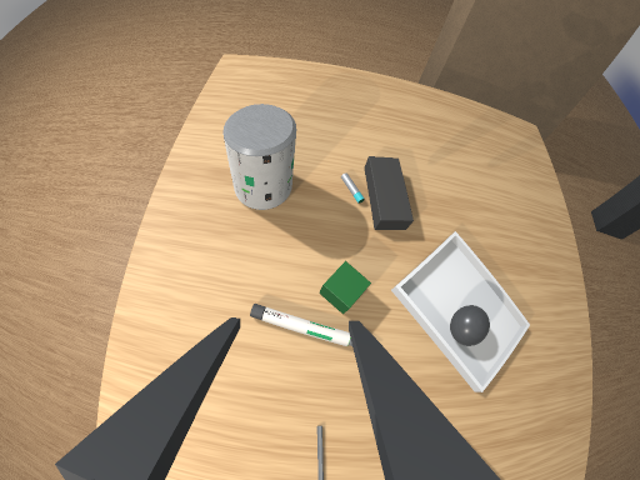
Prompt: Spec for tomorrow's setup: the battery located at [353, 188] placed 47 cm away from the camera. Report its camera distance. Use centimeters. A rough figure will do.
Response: 38

